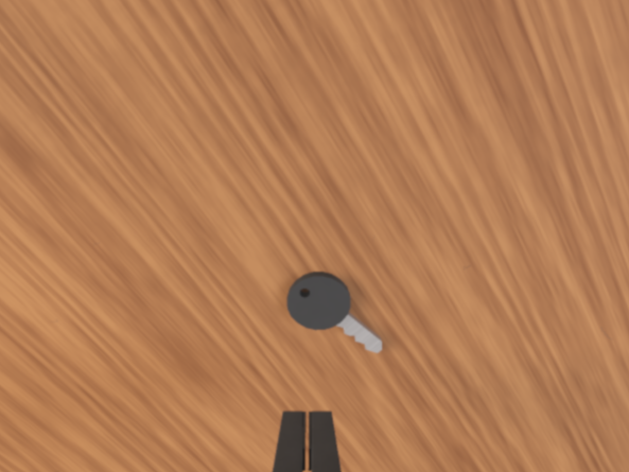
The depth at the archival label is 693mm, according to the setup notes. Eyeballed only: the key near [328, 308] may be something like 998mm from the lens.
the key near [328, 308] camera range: 167mm
